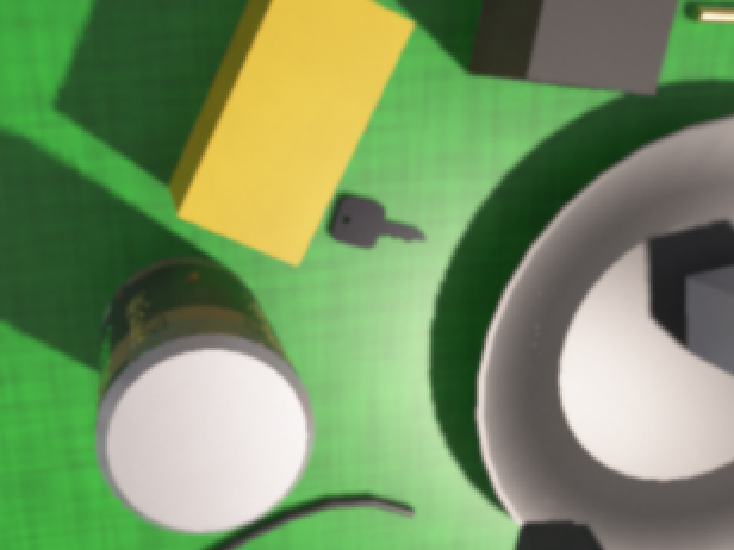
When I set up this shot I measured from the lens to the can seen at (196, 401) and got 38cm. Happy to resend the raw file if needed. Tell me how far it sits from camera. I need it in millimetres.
380 mm.
